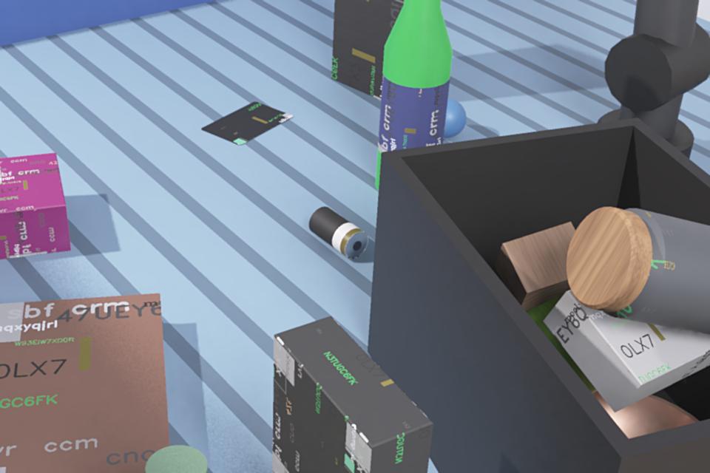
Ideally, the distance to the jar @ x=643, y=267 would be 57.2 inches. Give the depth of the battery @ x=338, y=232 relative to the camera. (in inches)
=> That's 36.1 inches.
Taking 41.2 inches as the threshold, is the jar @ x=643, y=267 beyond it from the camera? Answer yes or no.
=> No
